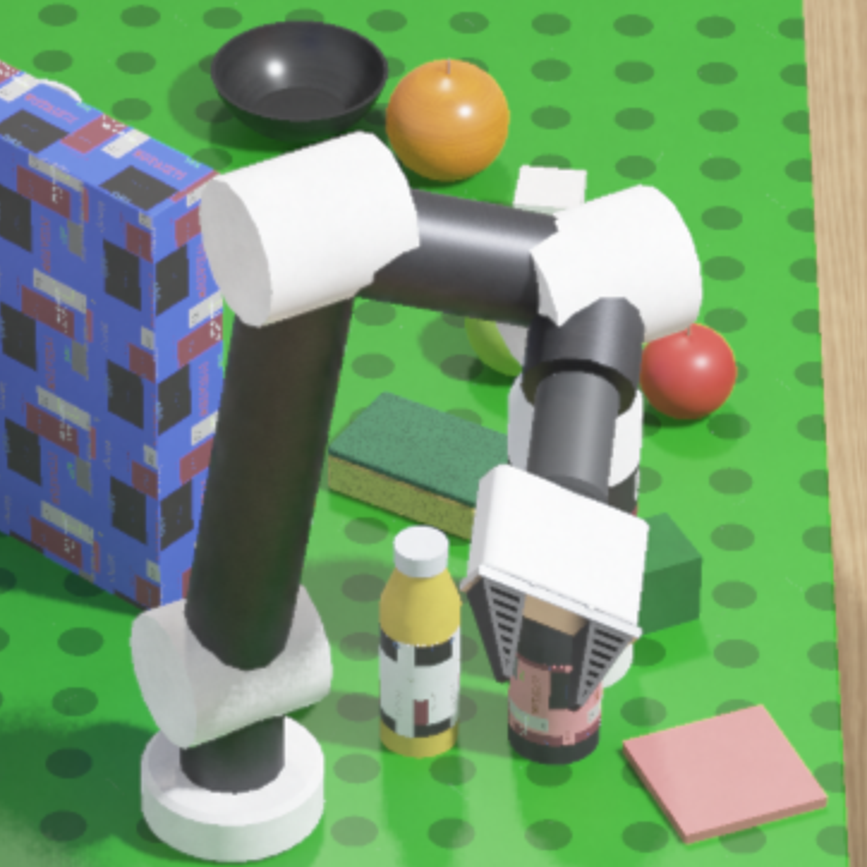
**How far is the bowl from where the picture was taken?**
~4.1 m

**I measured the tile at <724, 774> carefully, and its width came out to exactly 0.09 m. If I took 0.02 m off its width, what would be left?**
0.07 m

